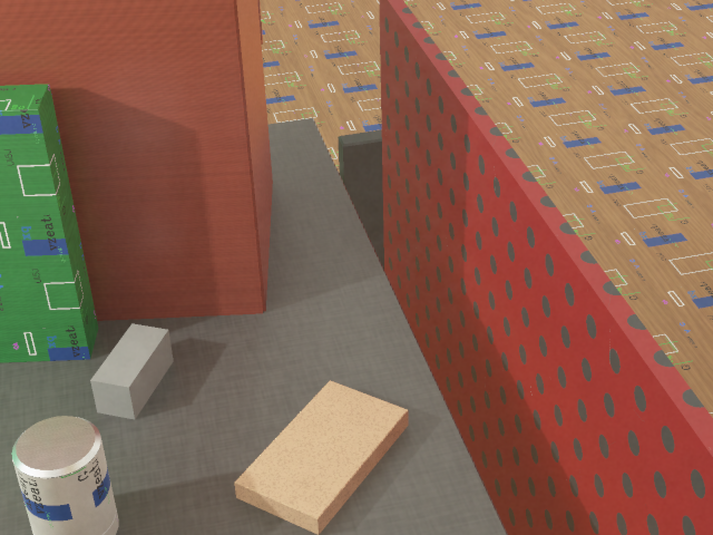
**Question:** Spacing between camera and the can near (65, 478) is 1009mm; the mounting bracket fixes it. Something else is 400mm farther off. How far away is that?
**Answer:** 1409mm

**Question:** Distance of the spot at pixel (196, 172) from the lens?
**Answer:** ~1261mm

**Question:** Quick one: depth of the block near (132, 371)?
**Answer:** ~1223mm

